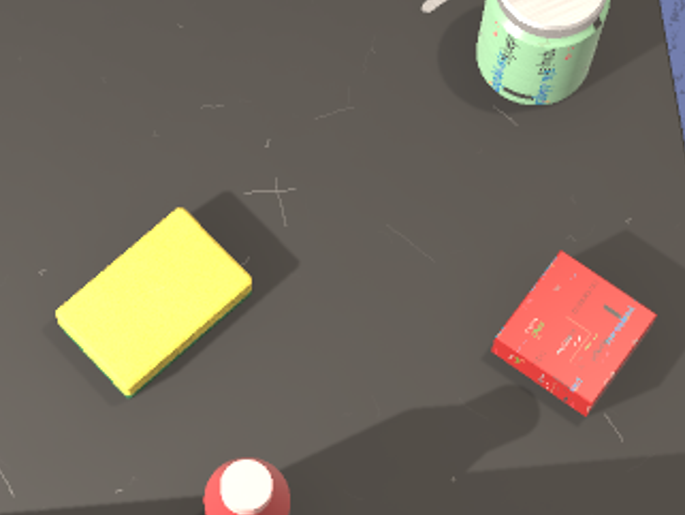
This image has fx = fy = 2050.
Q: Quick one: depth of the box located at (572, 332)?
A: ~130.3 centimetres
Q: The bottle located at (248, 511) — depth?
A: ~117.8 centimetres
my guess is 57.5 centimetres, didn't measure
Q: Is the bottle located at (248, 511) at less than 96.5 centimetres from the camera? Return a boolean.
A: False
